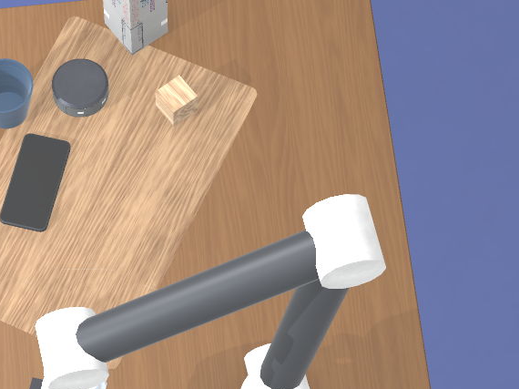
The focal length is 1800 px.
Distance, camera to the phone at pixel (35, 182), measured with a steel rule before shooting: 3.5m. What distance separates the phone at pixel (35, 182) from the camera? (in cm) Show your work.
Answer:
Distance ≈ 350.0 cm, as given
There's nothing to calculate: the depth is 350.0 cm.
